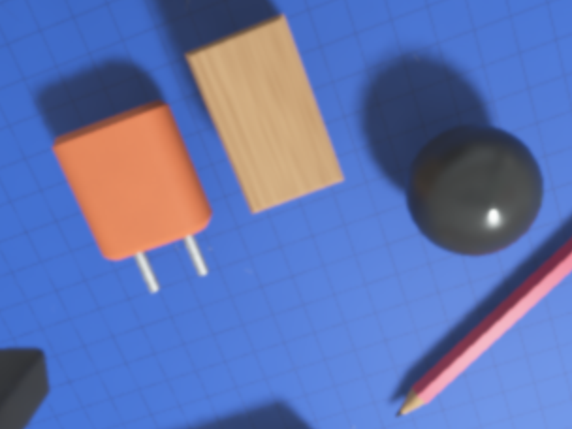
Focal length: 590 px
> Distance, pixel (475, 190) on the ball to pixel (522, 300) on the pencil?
0.066 metres
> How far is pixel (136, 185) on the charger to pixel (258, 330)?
0.076 metres
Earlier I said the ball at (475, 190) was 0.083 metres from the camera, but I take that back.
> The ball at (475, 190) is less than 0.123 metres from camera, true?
No
